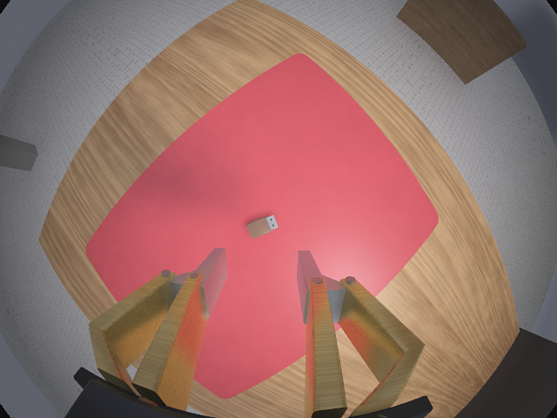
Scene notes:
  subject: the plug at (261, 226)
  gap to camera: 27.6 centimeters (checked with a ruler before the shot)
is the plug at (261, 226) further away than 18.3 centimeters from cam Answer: Yes.
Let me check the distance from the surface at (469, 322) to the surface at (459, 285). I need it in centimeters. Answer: 15 centimeters.
